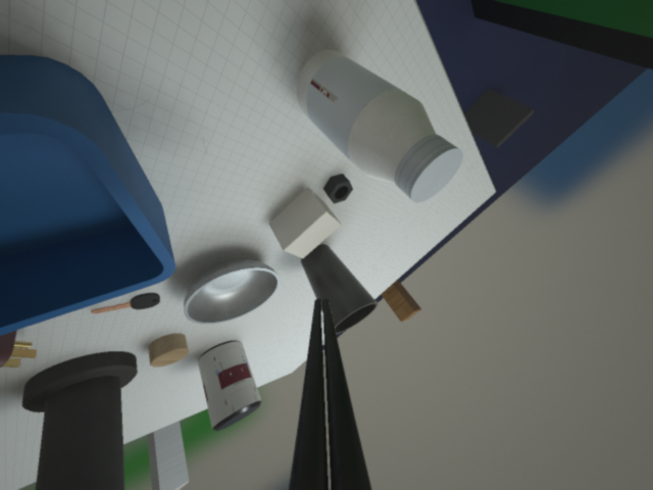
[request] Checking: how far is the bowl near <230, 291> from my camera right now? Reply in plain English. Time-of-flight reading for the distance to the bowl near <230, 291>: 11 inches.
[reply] The distance from the camera to the bowl near <230, 291> is 11 inches.
